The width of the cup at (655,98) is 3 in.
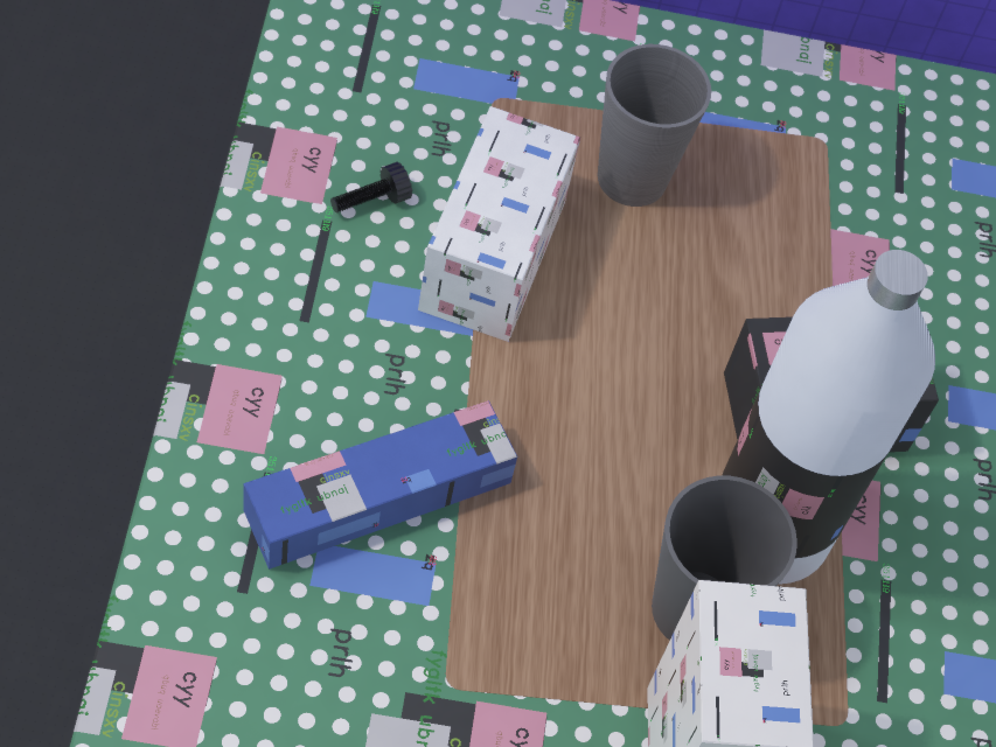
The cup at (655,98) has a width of 3 in.
